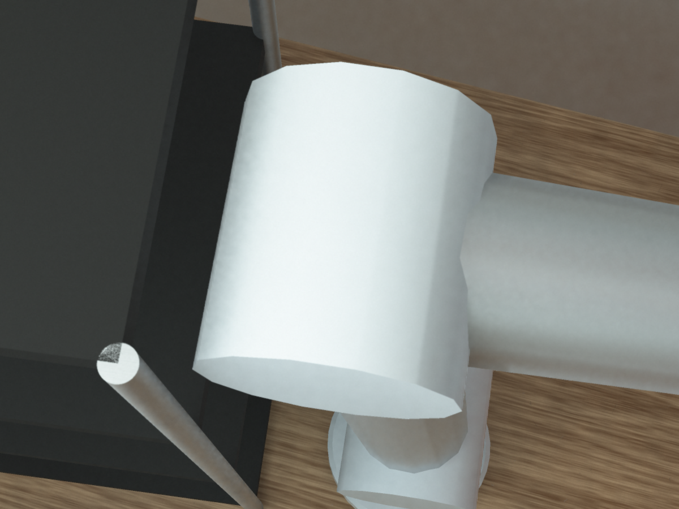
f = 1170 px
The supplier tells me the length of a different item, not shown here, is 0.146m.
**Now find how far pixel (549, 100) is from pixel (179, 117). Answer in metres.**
1.085 meters

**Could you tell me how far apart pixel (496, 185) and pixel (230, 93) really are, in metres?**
0.222 meters

